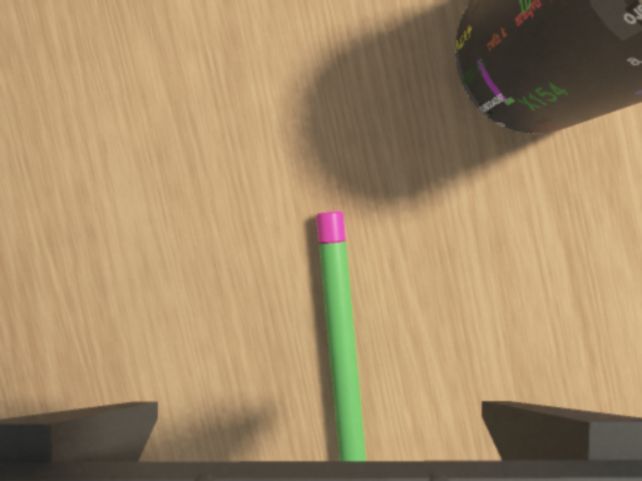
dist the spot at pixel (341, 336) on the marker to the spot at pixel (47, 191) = 14.6 centimeters.
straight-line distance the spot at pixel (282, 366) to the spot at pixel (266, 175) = 8.8 centimeters.
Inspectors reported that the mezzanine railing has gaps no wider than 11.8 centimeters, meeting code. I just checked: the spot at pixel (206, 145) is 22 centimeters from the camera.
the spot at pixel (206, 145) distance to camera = 22 centimeters.
